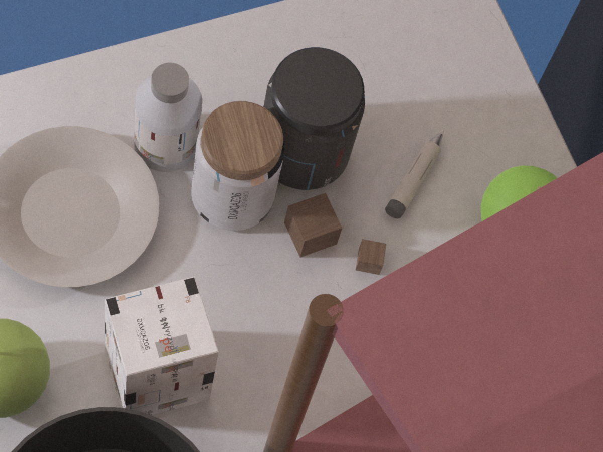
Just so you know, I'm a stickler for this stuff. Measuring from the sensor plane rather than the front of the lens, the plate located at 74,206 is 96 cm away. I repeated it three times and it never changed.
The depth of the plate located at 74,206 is 96 cm.
